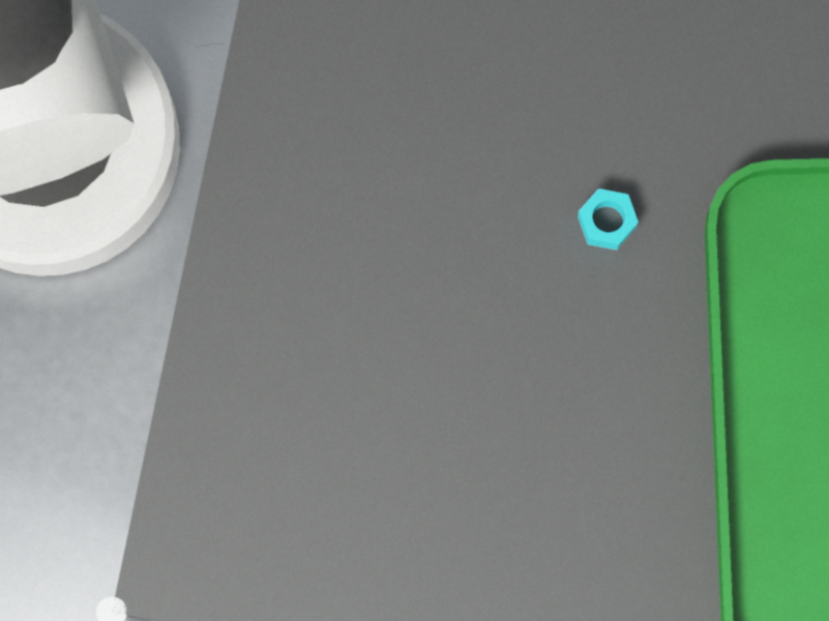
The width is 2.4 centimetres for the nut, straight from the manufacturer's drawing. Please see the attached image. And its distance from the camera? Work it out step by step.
Actual span = 2.4 cm (from the question)
Edges: (578, 213), (636, 224)
Span in pixels = √((636 - 578)² + (224 - 213)²) = 59 px
Focal length ≈ 2750 px
Distance from the camera = focal length × actual span / span in pixels = 2750 × 2.4 / 59 = 111.9 cm
